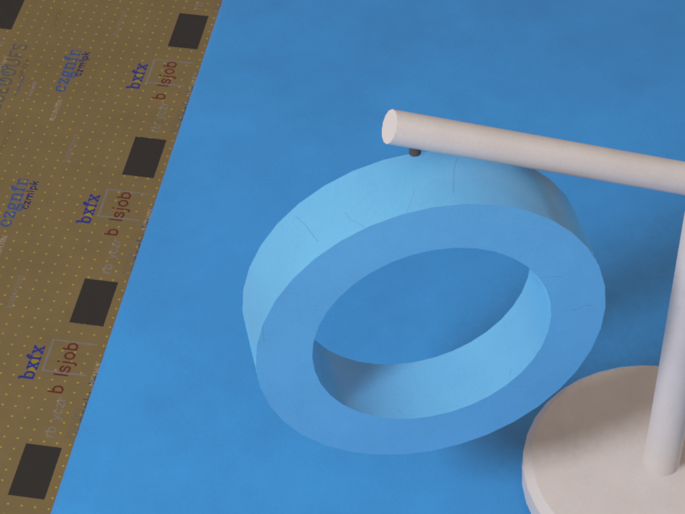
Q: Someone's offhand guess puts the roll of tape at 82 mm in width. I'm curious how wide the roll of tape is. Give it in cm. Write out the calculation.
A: Distance from the camera: about 61.6 cm
Edges: (249, 343), (596, 259)
Span in pixels = sqrt((596 - 249)^2 + (343 - 259)^2) = 357 px
Focal length: about 2020 px
Real span = distance from the camera * span in pixels / focal length = 61.6 * 357 / 2020 = 10.9 cm
